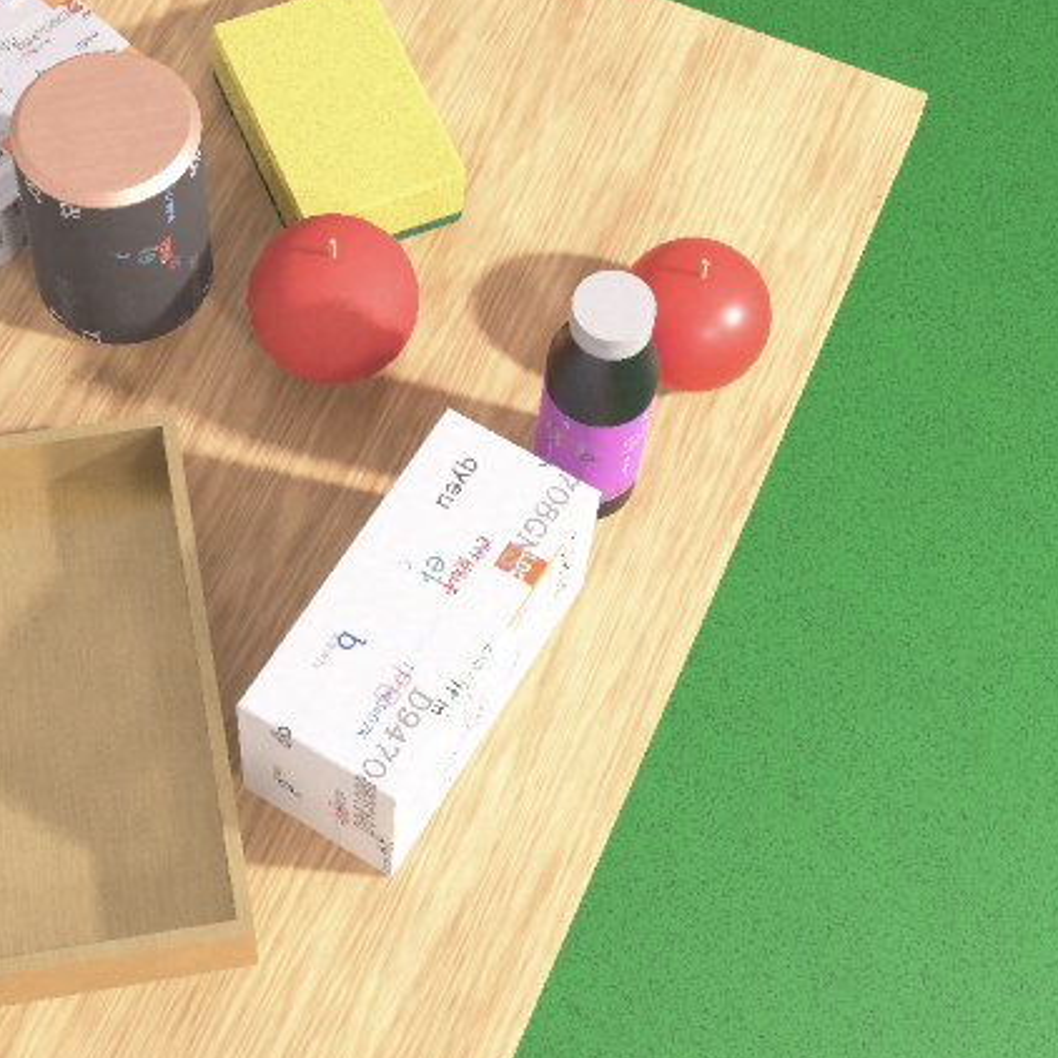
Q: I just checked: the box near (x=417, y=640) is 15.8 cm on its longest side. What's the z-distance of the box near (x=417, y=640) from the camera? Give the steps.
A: True size = 15.8 cm (from the question)
Opposite edges: (296, 817), (532, 456)
Size in the image = √((532 - 296)² + (817 - 456)²) = 431 px
Focal length ≈ 2490 px
Distance = focal length · true size / size in the image = 2490 · 15.8 / 431 = 91.3 cm
